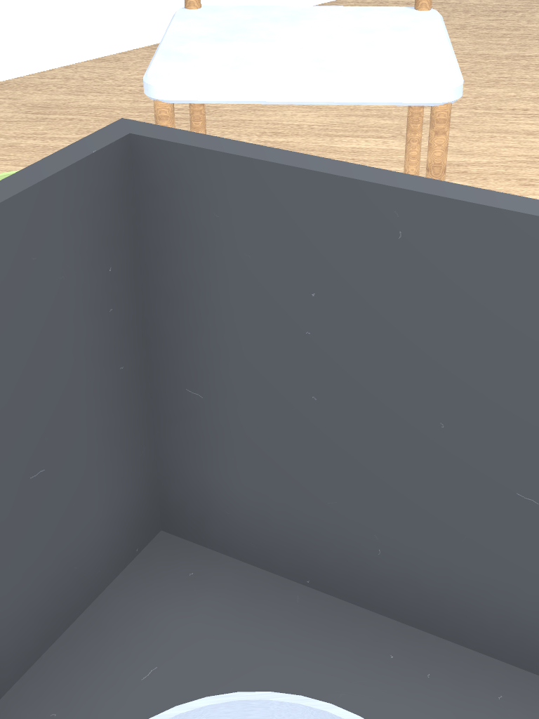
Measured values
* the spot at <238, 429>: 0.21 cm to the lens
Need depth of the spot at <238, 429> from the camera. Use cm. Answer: 0.21 cm can't be right. It looks like about 38 cm.
